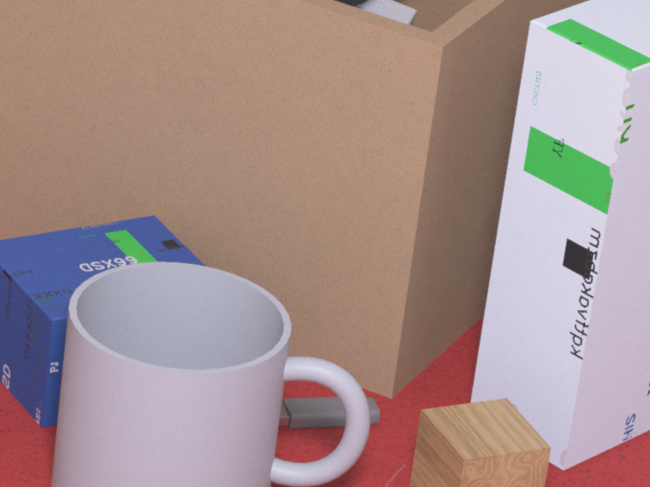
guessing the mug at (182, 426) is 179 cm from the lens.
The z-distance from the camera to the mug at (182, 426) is 152 cm.
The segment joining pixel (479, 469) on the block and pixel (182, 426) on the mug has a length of 13 cm.
